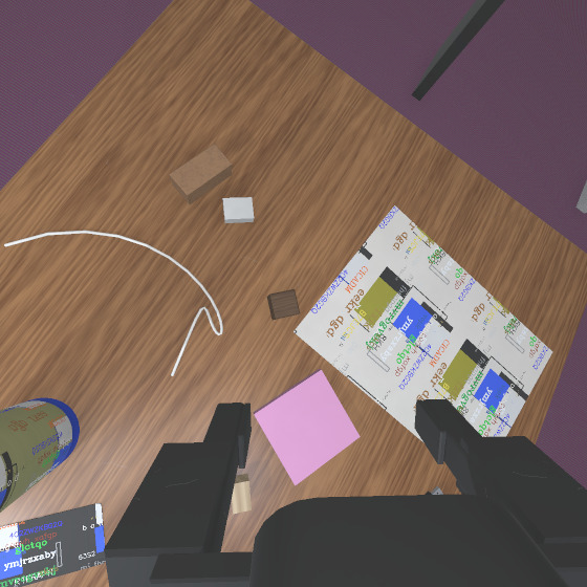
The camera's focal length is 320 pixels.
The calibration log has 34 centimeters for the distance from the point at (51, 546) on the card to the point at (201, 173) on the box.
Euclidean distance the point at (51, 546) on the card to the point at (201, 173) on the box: 34 centimeters
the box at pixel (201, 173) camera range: 30.2 centimeters
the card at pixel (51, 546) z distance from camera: 26.2 centimeters
